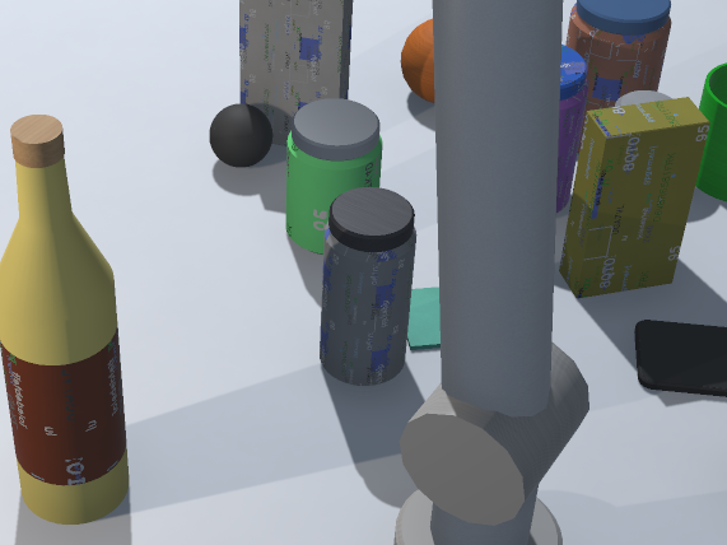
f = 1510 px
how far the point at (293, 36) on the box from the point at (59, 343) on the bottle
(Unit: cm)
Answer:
47.6
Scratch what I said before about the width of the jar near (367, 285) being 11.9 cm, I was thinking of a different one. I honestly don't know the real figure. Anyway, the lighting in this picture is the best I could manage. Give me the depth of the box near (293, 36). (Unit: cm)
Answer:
129.7
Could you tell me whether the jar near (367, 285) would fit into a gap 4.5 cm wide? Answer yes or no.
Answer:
No.
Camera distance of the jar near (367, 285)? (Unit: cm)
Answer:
106.4
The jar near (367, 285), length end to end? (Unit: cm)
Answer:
15.1
